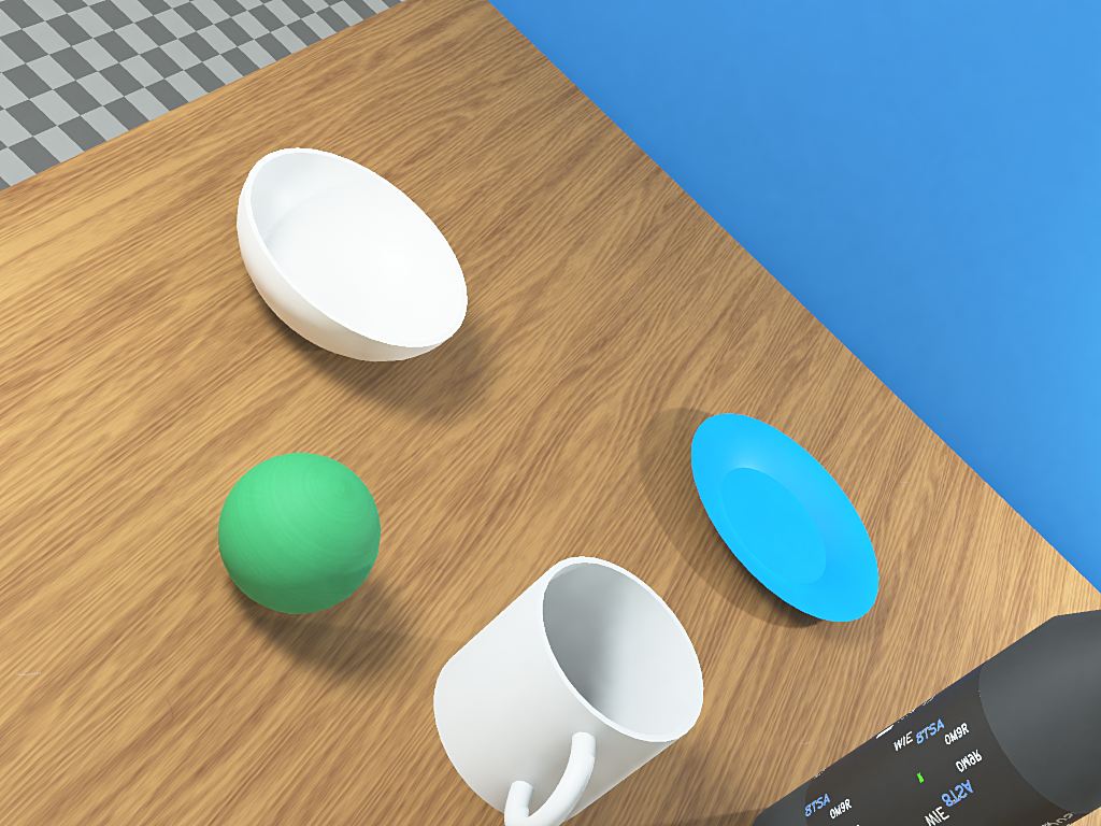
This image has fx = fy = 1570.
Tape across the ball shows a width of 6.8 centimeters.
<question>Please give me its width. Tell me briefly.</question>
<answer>Based on your figure, 6.8 centimeters.</answer>
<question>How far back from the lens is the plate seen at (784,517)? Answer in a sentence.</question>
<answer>That's 100.1 centimeters.</answer>
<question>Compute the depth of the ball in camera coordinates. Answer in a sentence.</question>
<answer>The camera is 65.2 centimeters from the ball.</answer>
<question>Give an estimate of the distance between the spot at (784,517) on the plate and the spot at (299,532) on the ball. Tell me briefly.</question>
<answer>43.1 centimeters</answer>
